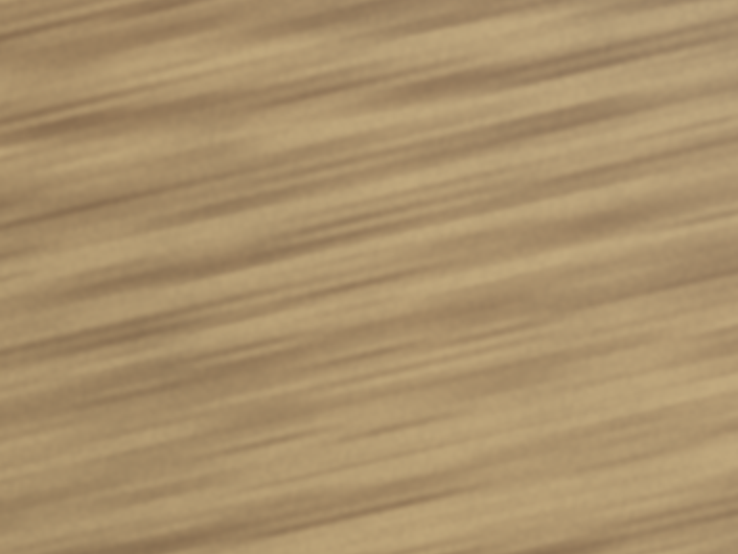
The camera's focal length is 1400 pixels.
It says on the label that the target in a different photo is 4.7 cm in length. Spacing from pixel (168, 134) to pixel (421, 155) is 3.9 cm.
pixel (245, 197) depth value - 21.5 cm
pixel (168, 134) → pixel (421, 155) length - 3.9 cm
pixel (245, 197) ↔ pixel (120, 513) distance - 5.4 cm
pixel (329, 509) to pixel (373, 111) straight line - 6.3 cm
